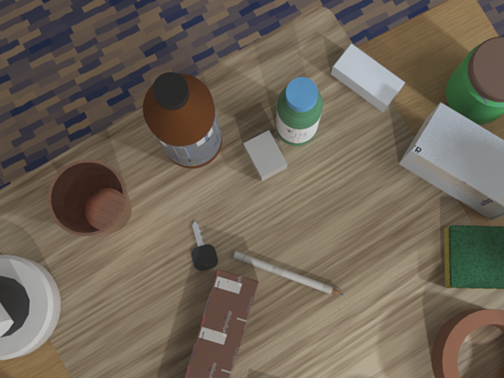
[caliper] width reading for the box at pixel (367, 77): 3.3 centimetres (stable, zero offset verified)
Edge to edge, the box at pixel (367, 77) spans 3.3 centimetres.
